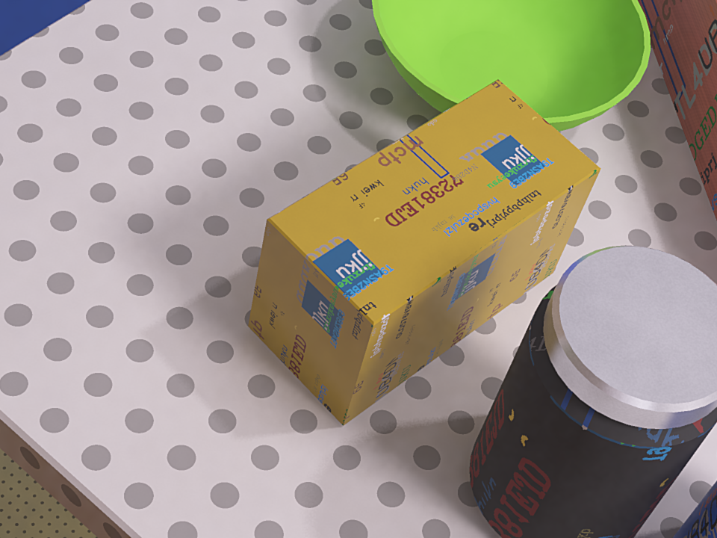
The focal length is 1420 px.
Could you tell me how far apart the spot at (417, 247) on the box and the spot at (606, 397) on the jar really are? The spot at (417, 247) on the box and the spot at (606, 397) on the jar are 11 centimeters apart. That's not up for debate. In the real scene, the spot at (417, 247) on the box and the spot at (606, 397) on the jar are separated by 11 centimeters, point to point.
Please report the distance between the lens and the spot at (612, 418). In camera coordinates, the spot at (612, 418) has a depth of 47 centimeters.
